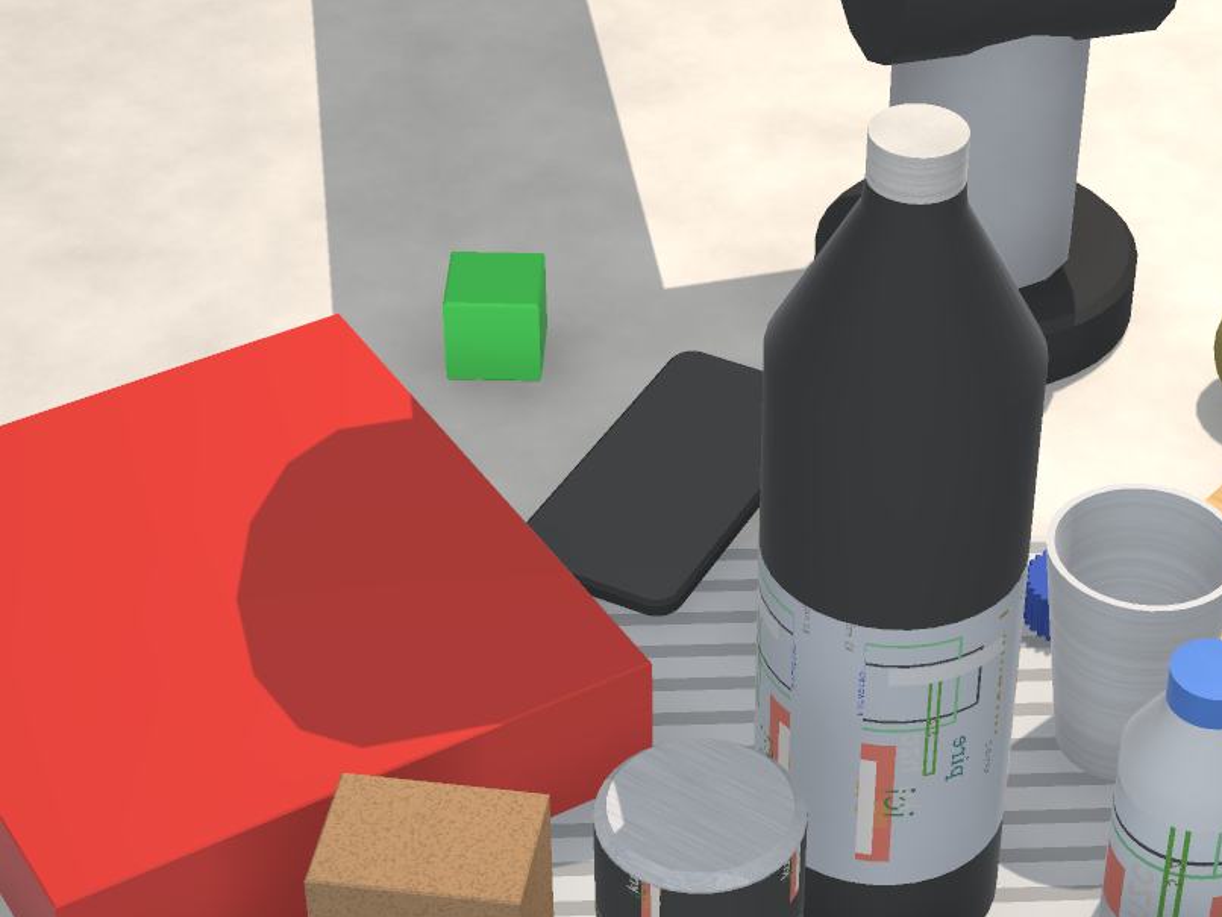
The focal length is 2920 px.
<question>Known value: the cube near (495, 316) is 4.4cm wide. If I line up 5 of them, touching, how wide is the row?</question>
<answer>22cm</answer>
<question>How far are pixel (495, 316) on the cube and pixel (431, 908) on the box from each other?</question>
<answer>36.8cm</answer>
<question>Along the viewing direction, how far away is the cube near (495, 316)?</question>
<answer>124.8cm</answer>
